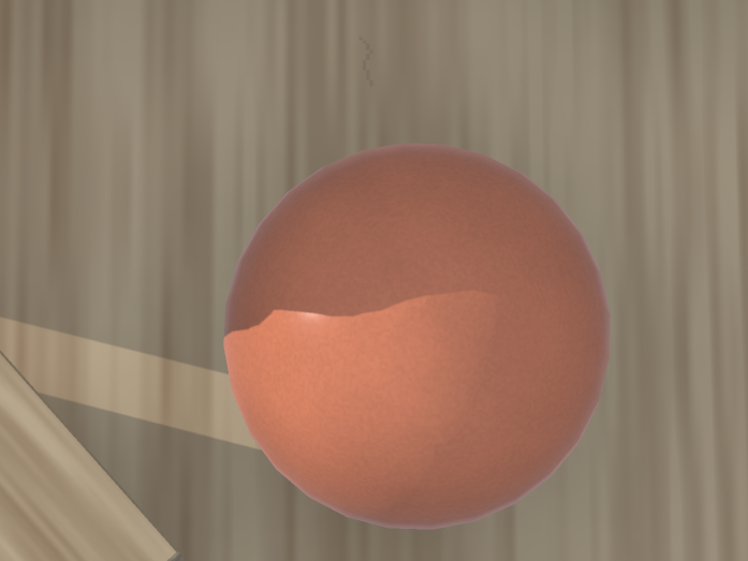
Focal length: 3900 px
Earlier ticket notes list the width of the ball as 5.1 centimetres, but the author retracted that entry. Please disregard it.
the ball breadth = 6.5 centimetres
